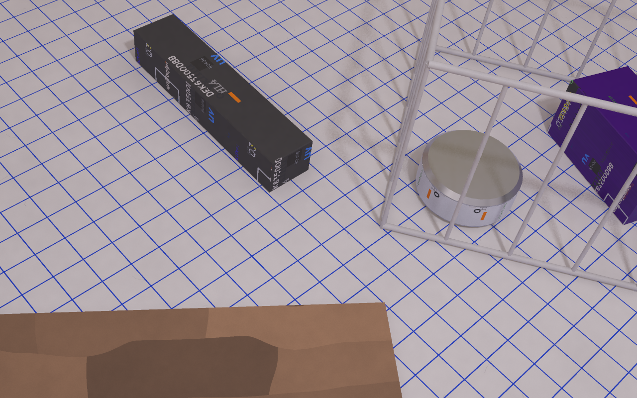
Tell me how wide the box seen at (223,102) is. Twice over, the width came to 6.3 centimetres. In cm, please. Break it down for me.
True size = 6.3 cm (from the question)
Answer: 6.3 cm
